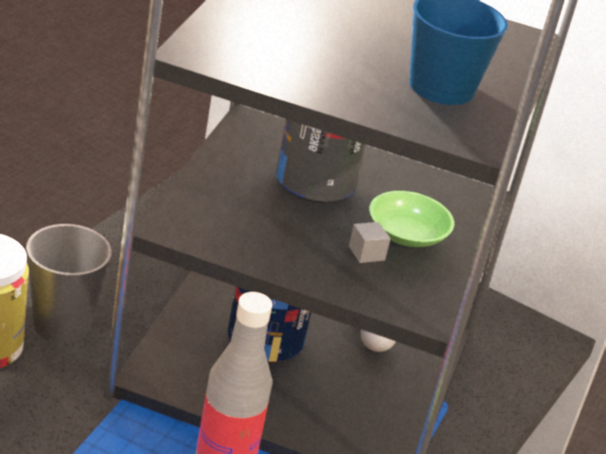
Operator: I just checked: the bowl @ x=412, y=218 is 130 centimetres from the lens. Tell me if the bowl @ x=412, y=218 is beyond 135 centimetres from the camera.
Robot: No.
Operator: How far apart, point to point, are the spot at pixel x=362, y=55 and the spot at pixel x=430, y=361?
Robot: ~38 centimetres.
